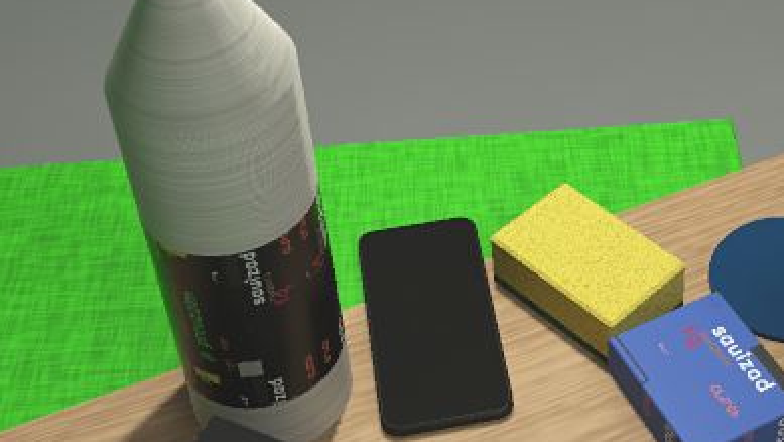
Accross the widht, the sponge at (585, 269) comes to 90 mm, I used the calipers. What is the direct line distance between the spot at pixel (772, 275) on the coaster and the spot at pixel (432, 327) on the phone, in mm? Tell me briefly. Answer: Straight line: 185 mm.
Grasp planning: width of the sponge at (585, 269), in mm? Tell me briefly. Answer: 90 mm wide.
